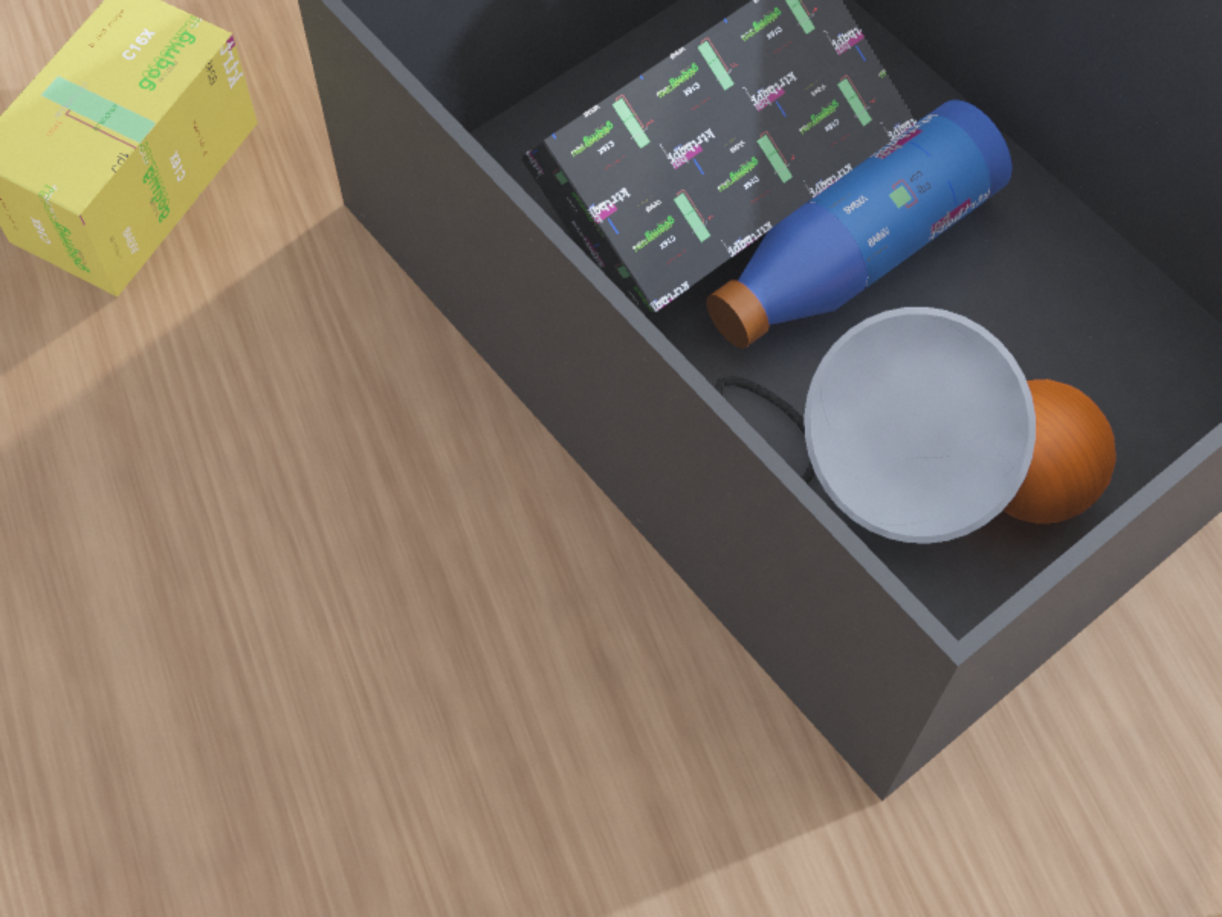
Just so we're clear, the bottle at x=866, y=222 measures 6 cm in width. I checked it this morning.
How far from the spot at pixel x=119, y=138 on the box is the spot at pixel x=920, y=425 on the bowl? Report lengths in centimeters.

48 cm

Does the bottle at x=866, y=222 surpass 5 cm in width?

yes

